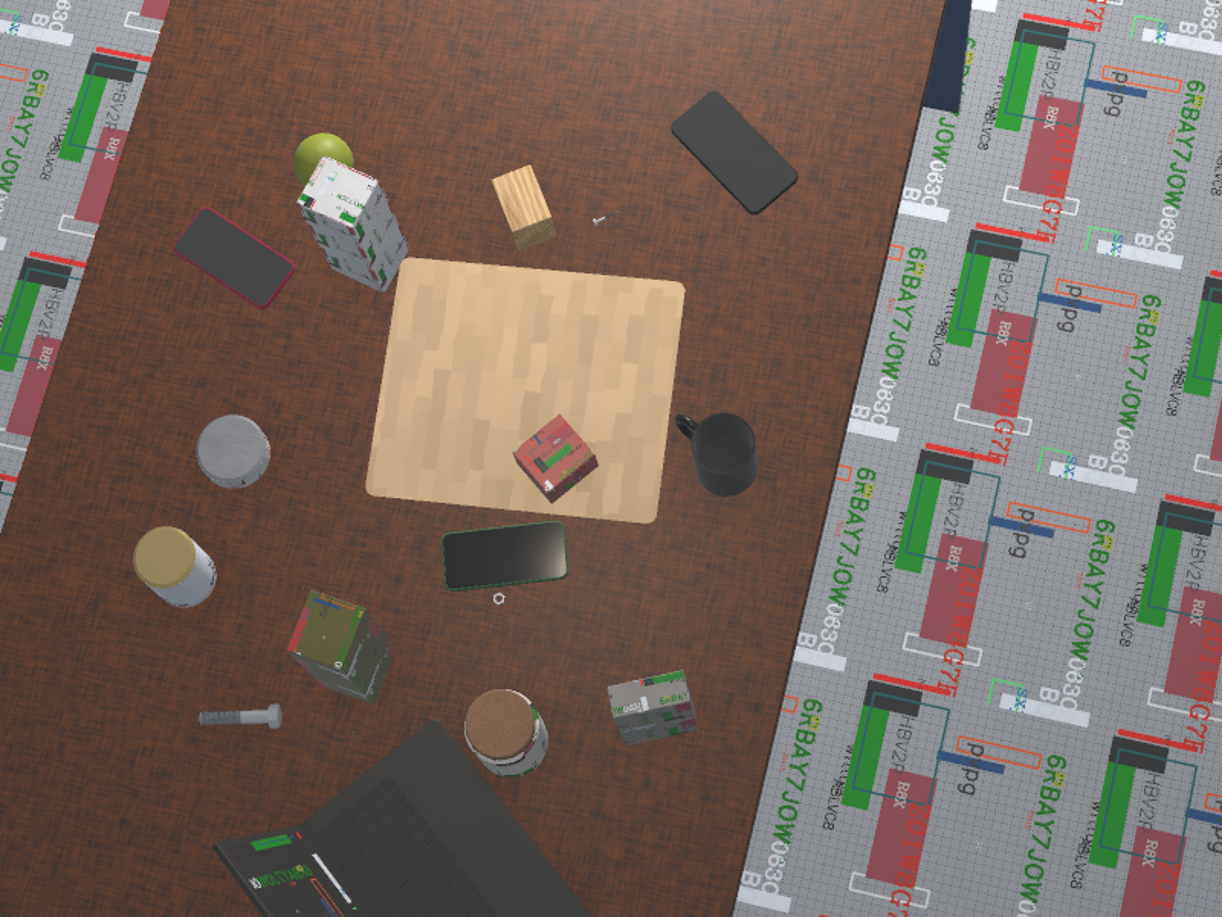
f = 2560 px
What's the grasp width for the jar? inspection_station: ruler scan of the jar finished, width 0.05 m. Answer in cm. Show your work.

Actual size = 5.0 cm (as stated)
There's nothing to calculate: the width is 5.0 cm.
